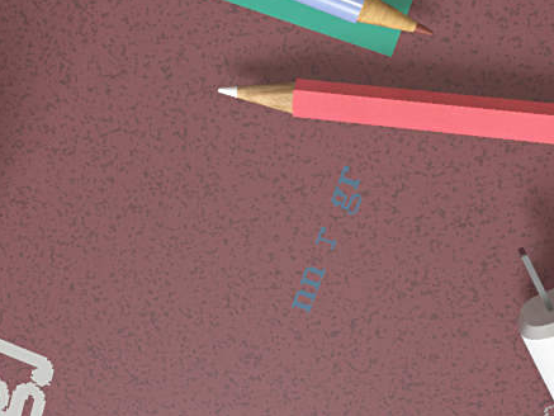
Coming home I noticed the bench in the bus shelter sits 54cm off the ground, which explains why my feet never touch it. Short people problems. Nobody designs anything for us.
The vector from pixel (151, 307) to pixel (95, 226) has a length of 3cm.
